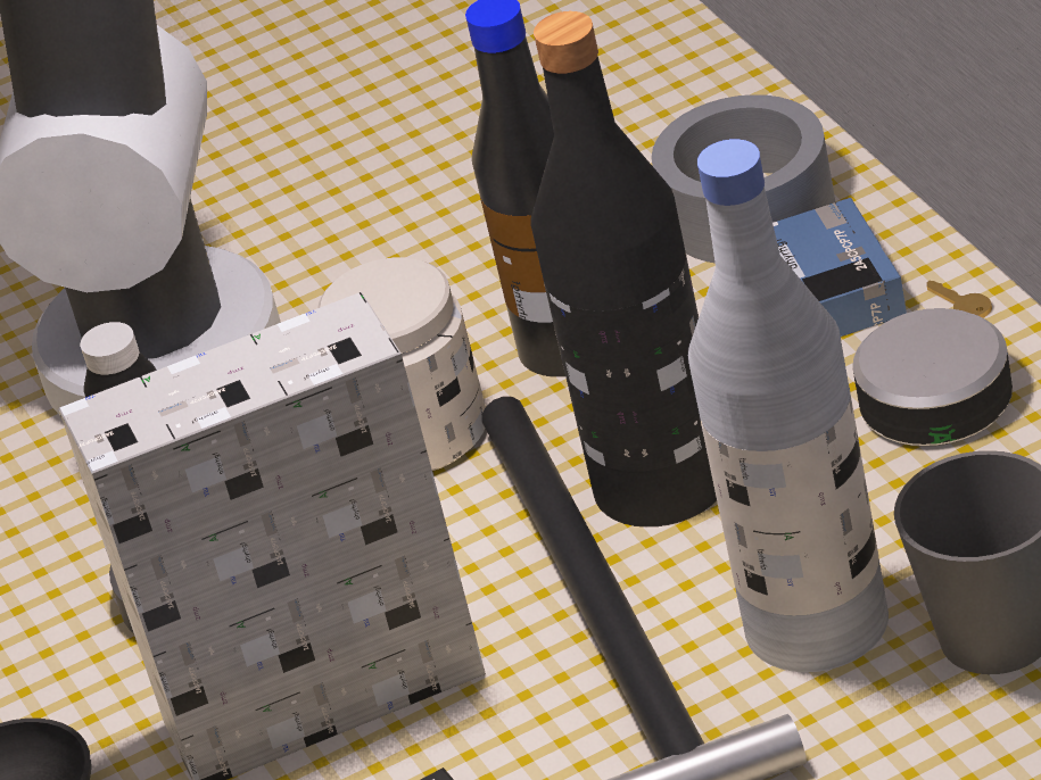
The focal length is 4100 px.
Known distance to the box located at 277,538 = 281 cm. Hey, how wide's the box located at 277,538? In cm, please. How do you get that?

Distance = 281.0 cm (from the question)
Edges: (121, 595), (435, 489)
Size in pixels = √((435 − 121)² + (595 − 489)²) = 331 px
Real size = distance × size in pixels / focal length = 281.0 × 331 / 4100 = 22.7 cm
